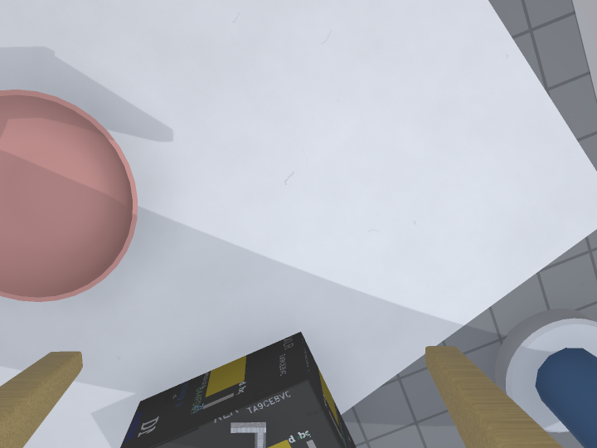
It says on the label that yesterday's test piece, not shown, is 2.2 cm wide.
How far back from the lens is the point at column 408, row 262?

36.9 cm

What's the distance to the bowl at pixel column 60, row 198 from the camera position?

34.1 cm

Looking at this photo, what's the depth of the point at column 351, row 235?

36.2 cm

